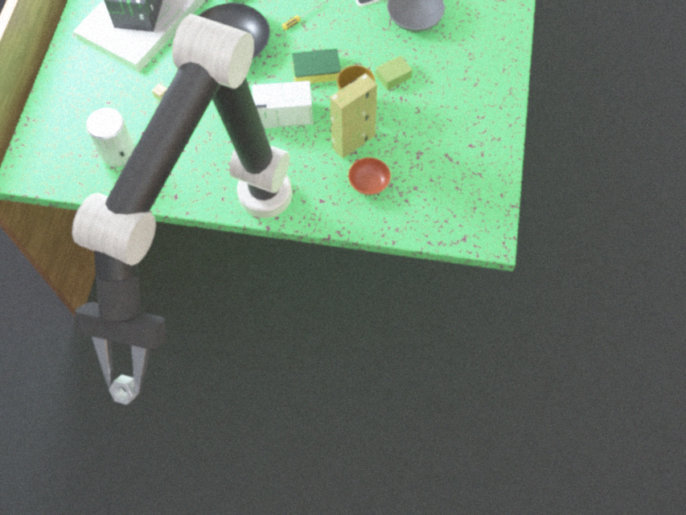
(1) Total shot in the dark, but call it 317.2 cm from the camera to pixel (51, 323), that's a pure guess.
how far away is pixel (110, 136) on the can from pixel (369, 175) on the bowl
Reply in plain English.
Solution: Straight line: 52.2 cm.
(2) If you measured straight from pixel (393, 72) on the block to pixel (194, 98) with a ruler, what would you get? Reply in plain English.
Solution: I'd say 70.5 cm.
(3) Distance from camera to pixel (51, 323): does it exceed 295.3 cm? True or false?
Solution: False.
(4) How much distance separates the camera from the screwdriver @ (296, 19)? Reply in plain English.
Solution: I'd say 185.9 cm.
